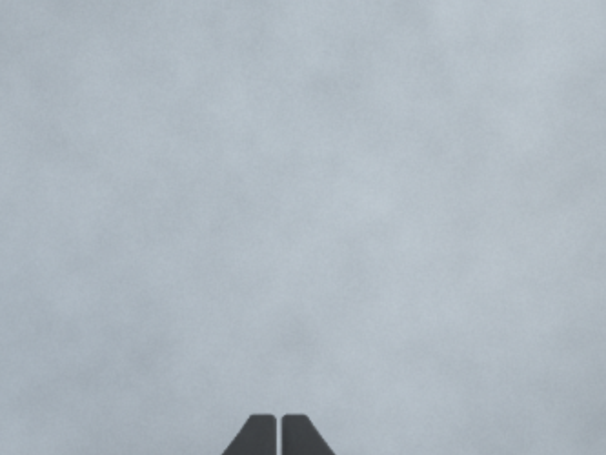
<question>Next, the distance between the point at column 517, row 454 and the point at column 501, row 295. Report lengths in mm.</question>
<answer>Approximately 53 mm.</answer>
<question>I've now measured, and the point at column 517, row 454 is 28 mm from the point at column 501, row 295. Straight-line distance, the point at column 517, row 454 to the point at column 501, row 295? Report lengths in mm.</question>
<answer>Using the given value, 28 mm.</answer>
